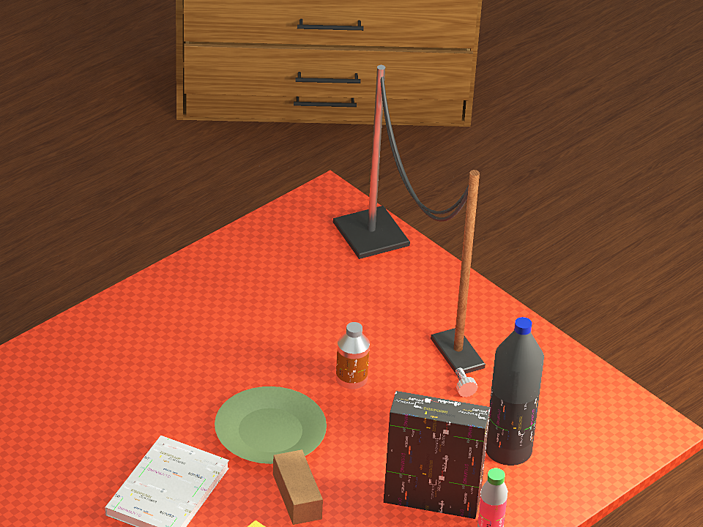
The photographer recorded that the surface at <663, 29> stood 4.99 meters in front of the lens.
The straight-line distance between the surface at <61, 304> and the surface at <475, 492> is 1.28 meters.
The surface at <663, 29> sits 4.99 meters from the camera.
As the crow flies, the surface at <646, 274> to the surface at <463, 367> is 1.02 meters.
